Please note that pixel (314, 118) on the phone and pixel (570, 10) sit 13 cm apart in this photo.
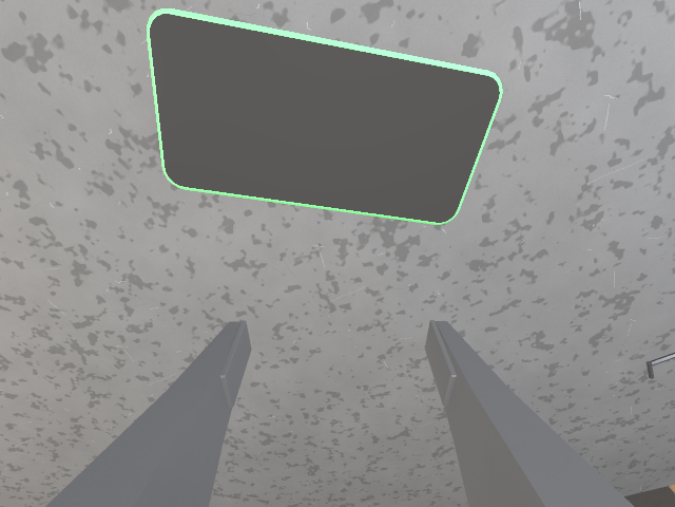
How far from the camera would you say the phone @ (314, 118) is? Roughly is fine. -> 16 cm
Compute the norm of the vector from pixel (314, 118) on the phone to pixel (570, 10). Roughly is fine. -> 13 cm
